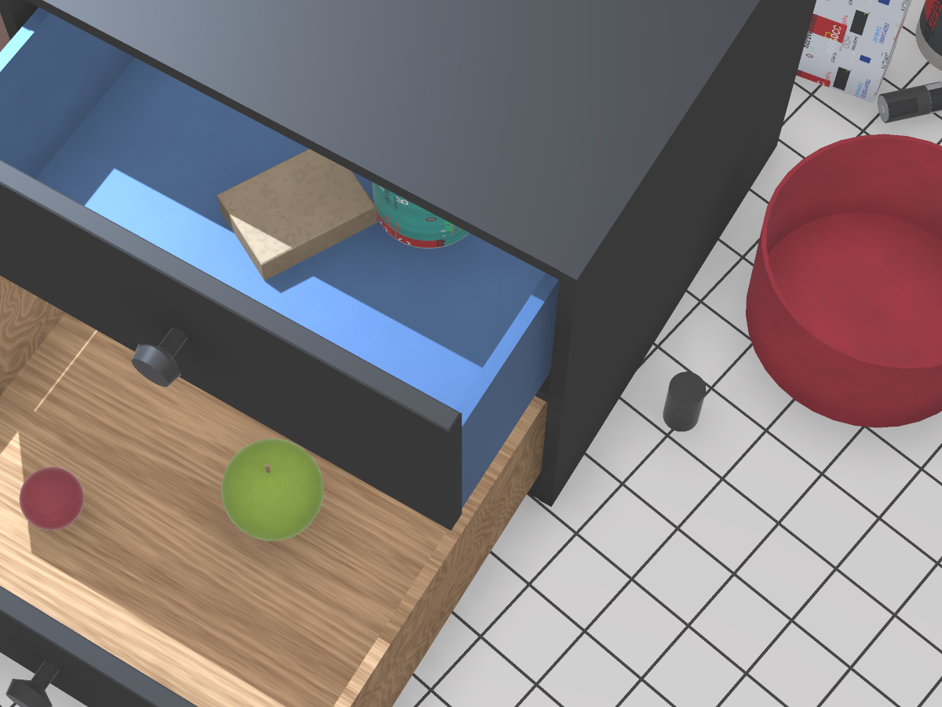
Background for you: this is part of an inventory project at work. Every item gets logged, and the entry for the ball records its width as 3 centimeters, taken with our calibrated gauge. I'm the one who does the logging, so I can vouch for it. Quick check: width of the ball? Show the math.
Physical size = 3.0 cm, as given
So the width is 3.0 cm.
